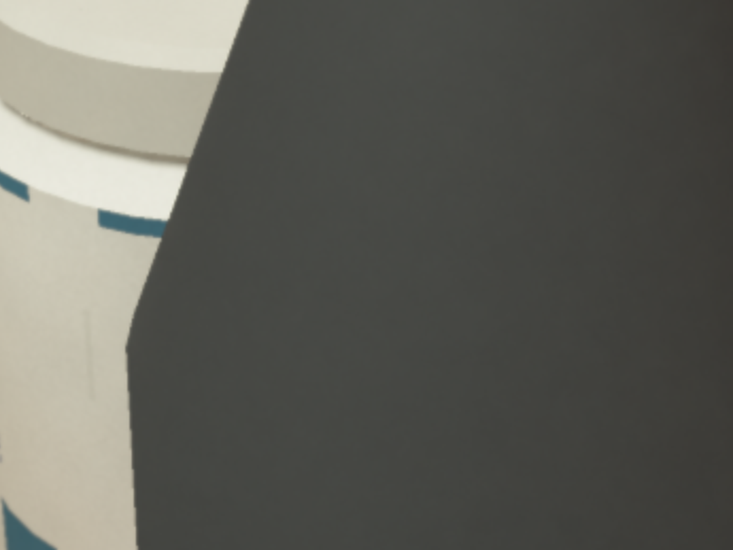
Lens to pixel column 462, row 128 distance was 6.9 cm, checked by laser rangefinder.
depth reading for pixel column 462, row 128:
6.9 cm.
